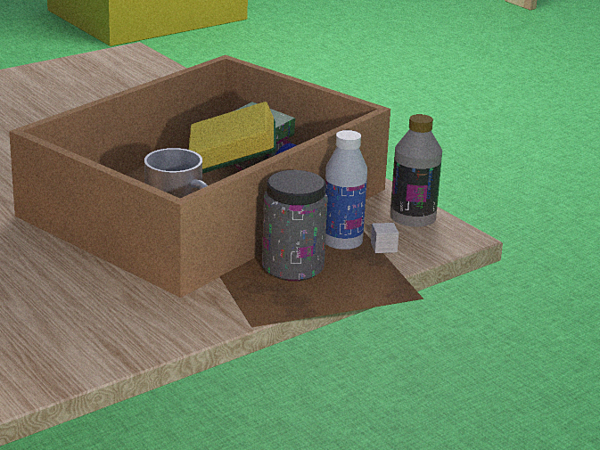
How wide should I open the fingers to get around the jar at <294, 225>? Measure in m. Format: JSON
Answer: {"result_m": 0.07}
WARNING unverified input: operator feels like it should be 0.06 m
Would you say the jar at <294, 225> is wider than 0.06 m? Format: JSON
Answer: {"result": true}
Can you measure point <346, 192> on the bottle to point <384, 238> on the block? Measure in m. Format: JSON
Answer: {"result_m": 0.08}
